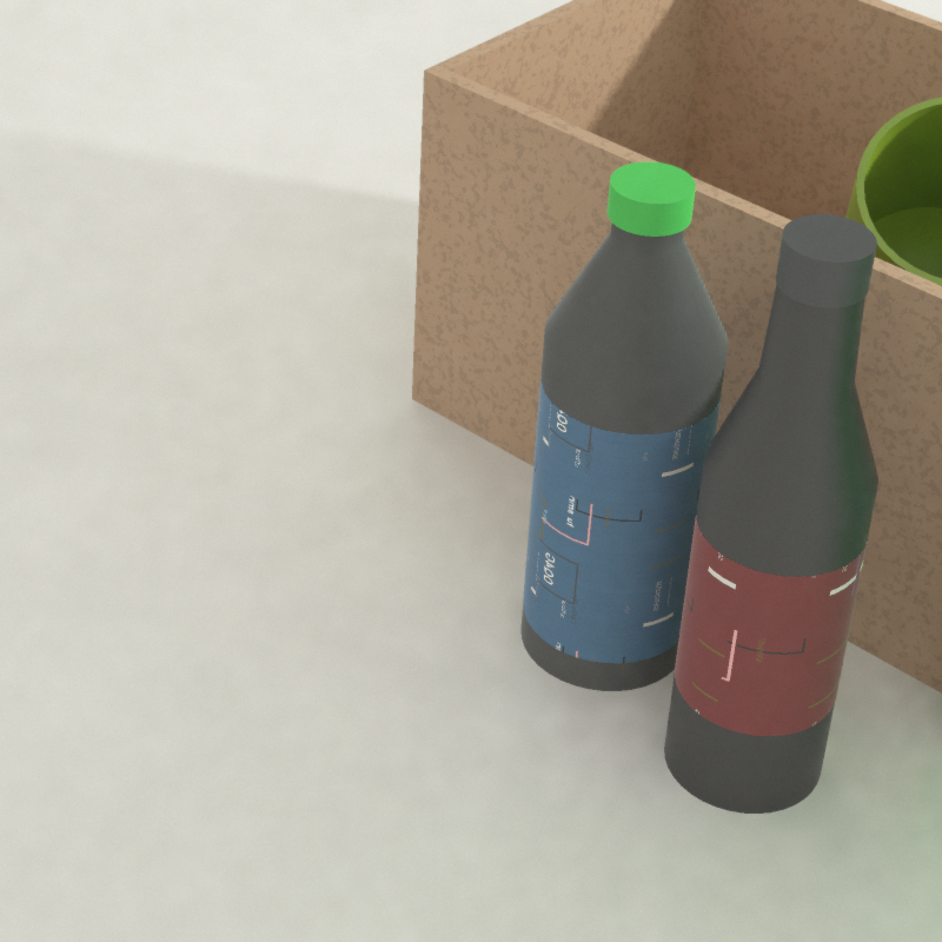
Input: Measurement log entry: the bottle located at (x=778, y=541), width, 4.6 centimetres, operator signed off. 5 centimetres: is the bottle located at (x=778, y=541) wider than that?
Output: no
